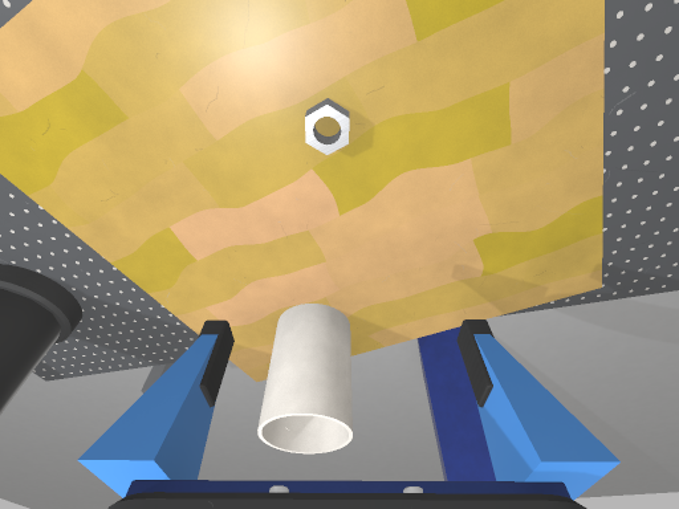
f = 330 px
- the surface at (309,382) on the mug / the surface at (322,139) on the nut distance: 173 mm
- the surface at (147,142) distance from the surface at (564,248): 315 mm
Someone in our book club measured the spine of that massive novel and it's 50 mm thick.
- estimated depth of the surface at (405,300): 308 mm
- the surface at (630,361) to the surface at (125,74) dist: 2500 mm
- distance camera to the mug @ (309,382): 251 mm
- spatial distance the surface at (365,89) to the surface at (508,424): 178 mm
